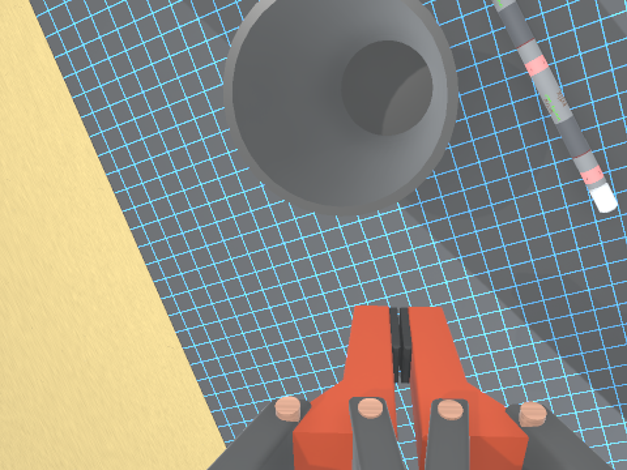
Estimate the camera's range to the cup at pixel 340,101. 25.6 cm or so.
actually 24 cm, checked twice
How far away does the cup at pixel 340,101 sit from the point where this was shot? That's 24 cm.
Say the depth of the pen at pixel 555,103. It's 21.7 cm away.
